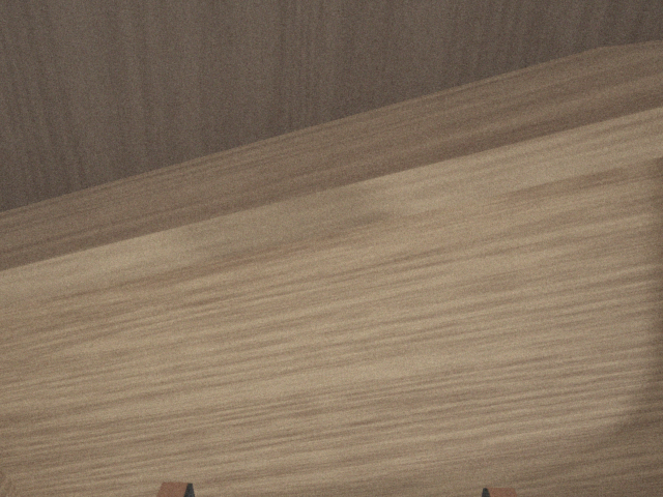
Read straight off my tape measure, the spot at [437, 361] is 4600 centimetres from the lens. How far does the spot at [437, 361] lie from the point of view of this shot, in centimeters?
I think there's been a mix-up: it looks like 14.7 centimetres, not 4600 centimetres.
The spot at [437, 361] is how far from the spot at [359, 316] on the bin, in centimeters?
2.9 centimetres
